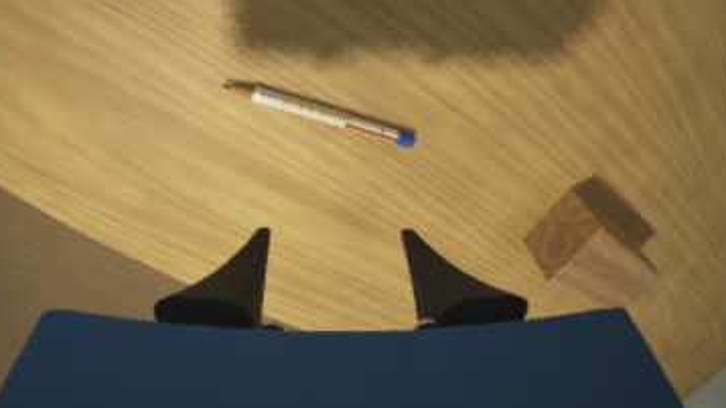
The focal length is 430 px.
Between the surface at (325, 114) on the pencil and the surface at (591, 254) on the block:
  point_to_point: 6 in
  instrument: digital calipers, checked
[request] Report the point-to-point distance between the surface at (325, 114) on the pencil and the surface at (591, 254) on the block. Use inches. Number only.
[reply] 6
